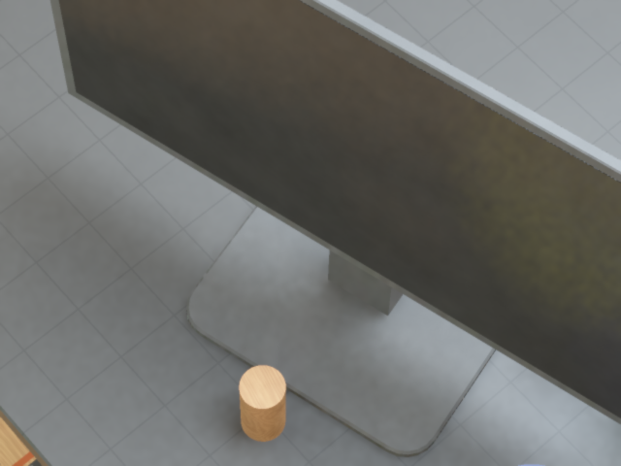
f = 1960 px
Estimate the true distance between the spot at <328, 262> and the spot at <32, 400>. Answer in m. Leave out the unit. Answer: 0.25
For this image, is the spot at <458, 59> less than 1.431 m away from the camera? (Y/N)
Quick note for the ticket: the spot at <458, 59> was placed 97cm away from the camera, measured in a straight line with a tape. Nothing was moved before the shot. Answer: Y.
